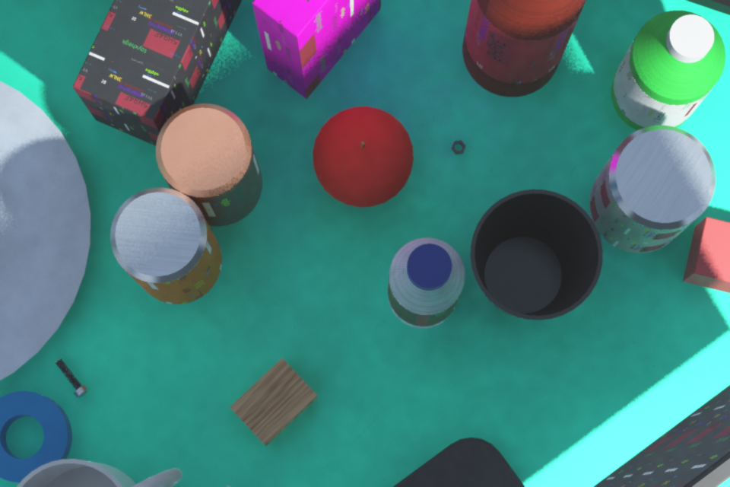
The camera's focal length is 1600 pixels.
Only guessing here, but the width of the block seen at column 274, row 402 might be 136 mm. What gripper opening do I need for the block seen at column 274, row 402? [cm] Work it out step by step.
Depth ~ 116.8 cm
Edge pixels: (248, 426), (299, 377)
Size in pixels = sqrt((299 - 248)**2 + (426 - 377)**2) = 71 px
Physical size = depth * size in pixels / focal length = 116.8 * 71 / 1600 = 5.2 cm
